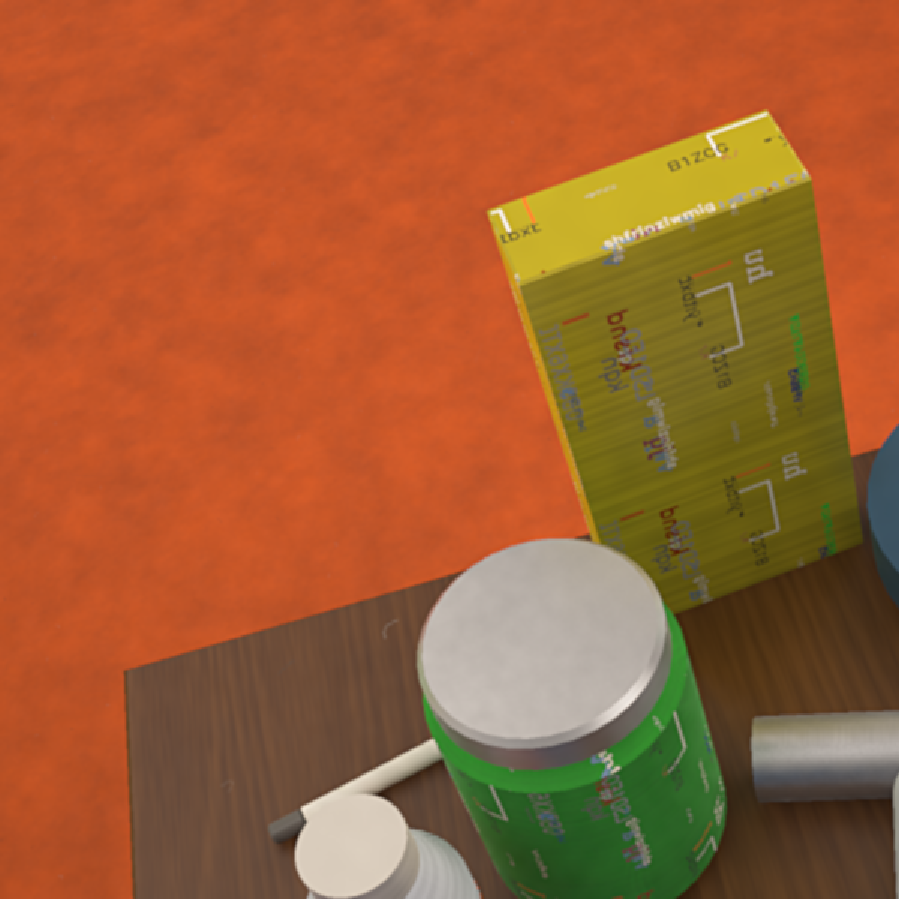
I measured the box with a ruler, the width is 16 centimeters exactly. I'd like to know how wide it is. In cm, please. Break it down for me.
True size ≈ 16.0 cm (given)
So the width is 16.0 cm.
